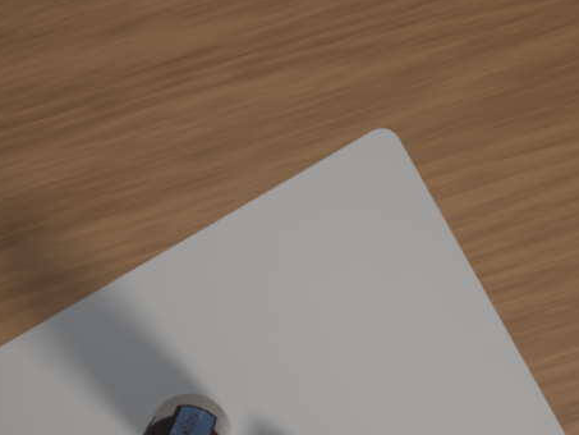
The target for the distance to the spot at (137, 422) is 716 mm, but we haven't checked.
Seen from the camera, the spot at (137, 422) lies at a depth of 349 mm.
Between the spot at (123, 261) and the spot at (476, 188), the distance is 210 mm.
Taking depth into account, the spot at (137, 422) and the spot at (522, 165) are 273 mm apart.
